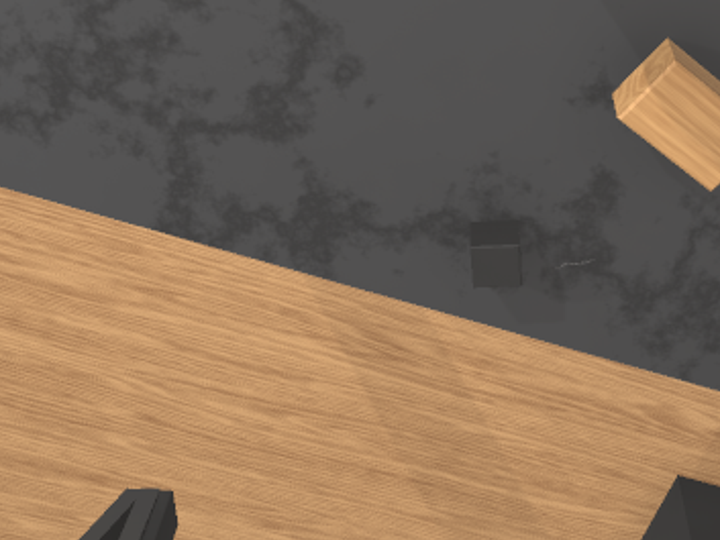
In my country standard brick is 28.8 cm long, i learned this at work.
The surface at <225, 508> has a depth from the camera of 182 cm.
